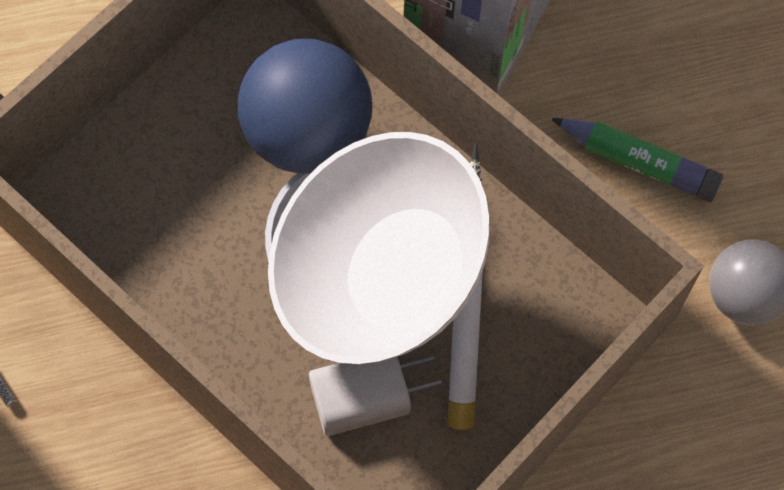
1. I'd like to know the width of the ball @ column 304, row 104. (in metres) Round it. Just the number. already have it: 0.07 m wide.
0.07
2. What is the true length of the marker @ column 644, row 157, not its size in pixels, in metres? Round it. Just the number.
0.1
